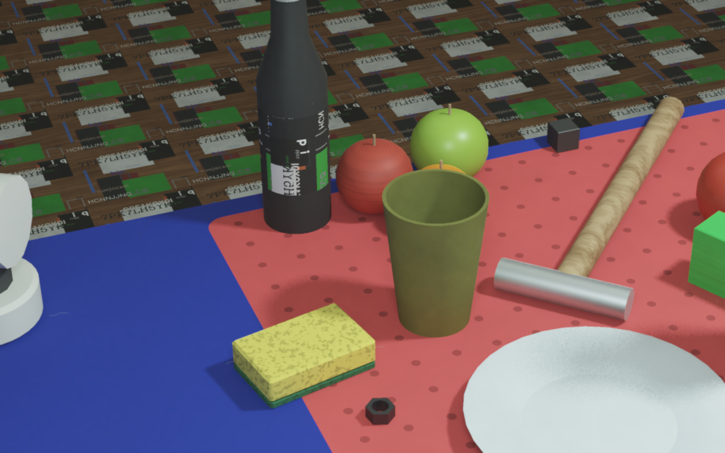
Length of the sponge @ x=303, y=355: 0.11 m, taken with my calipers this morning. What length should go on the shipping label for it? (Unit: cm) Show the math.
Actual size = 11.0 cm (given)
Answer: 11.0 cm
